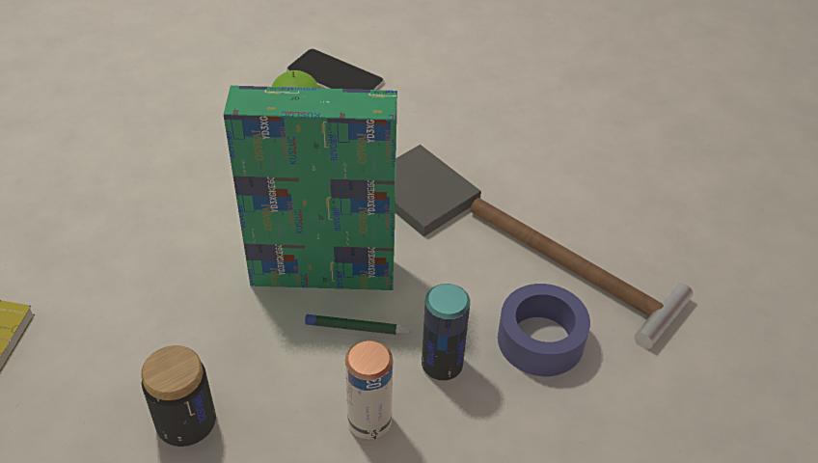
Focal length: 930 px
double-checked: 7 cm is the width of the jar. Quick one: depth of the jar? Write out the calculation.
Physical span ≈ 7.0 cm (your figure)
Endpoints: (147, 406), (209, 385)
Apparent span = sqrt((209 - 147)^2 + (406 - 385)^2) = 65 px
Depth = focal length * physical span / apparent span = 930 * 7.0 / 65 = 100.2 cm
